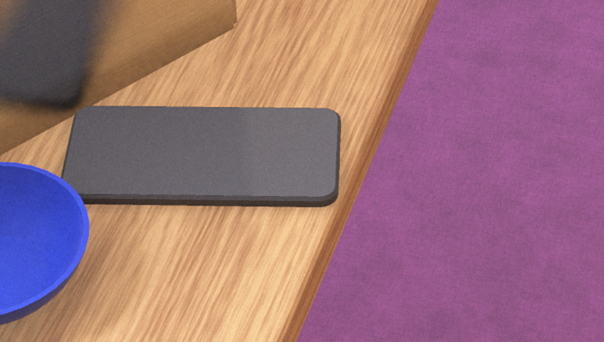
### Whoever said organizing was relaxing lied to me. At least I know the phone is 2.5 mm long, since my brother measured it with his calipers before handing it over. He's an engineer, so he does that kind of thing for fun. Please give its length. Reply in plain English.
About 158 mm, going by the photo. Is 2.5 mm a typo?

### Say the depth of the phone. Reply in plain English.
The depth is 894 mm.

